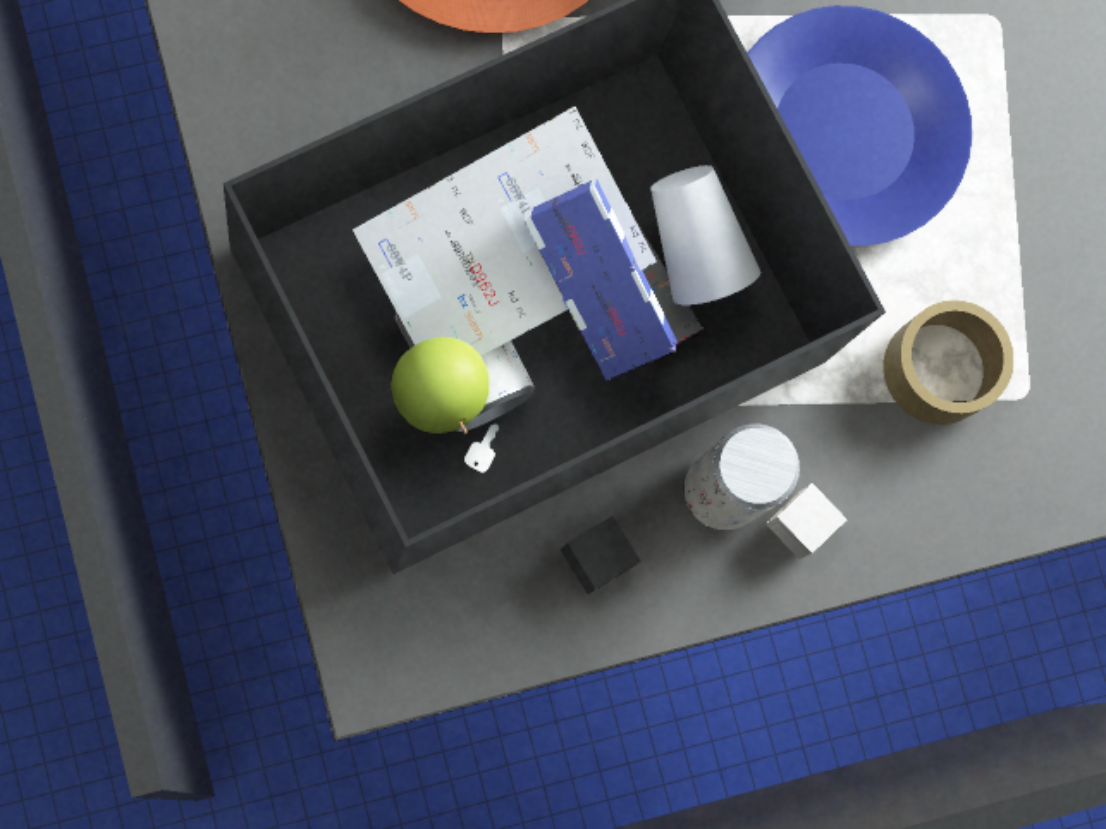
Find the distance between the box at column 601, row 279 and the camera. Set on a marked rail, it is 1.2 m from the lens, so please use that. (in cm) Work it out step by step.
Distance from the camera ≈ 120.0 cm (as stated)
There's nothing to calculate: the depth is 120.0 cm.
